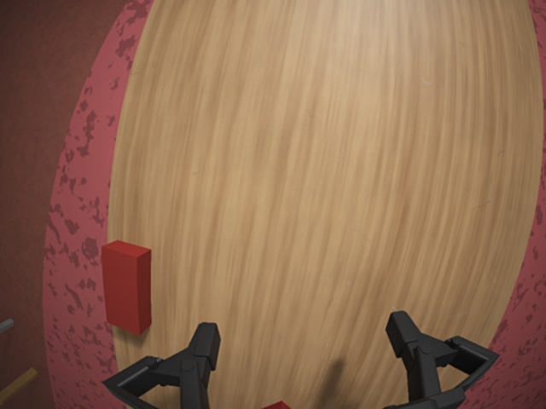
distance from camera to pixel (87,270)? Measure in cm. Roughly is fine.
I'd estimate 15 centimeters.
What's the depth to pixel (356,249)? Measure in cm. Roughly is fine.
Around 13 centimeters.
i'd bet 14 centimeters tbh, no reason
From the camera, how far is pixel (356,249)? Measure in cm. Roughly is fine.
I'd estimate 13 centimeters.
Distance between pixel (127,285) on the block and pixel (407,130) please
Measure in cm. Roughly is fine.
Straight line: 18 centimeters.
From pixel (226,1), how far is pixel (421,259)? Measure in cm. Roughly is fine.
roughly 19 centimeters
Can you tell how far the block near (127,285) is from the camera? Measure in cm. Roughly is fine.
Its depth is about 13 centimeters.
